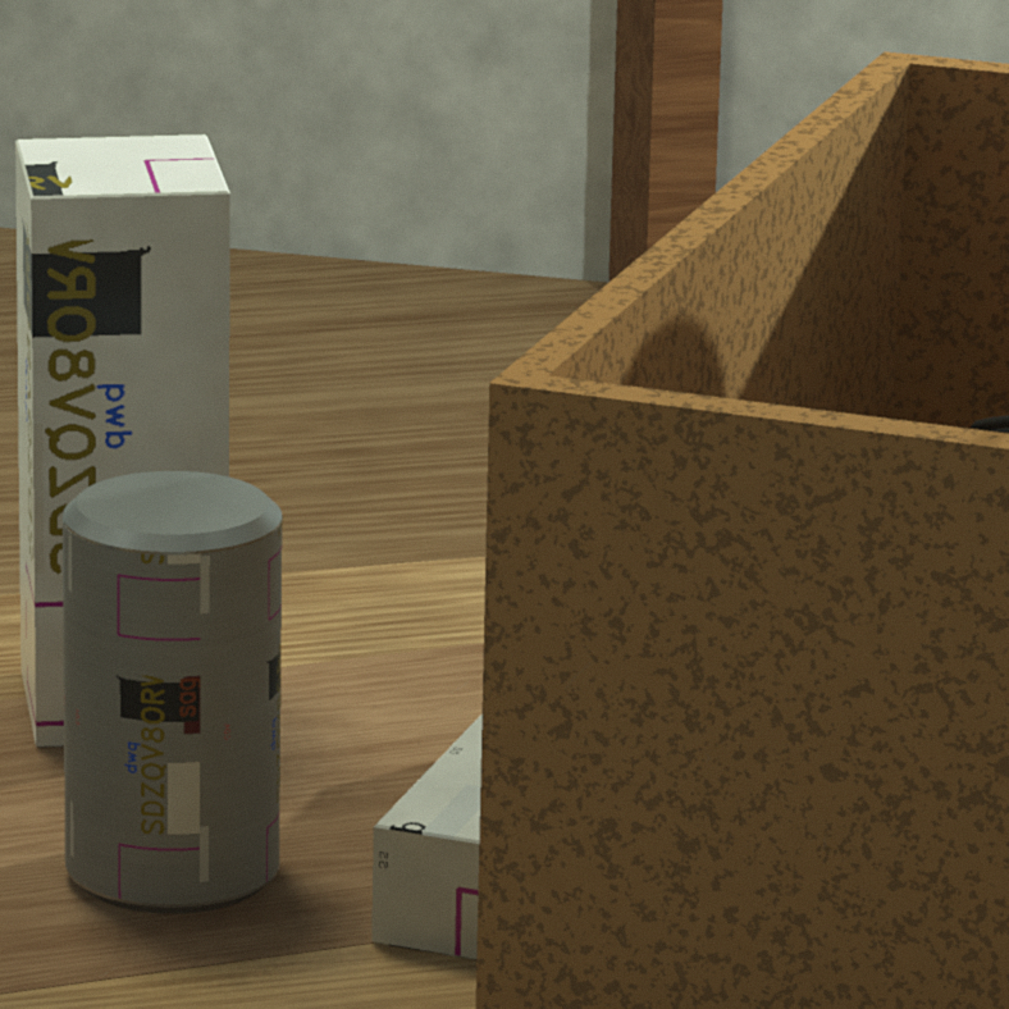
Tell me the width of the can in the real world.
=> Somewhere near 0.06 m.
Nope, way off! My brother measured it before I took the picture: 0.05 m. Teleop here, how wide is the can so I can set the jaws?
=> 0.05 m
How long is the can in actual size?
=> It's 0.1 m long.
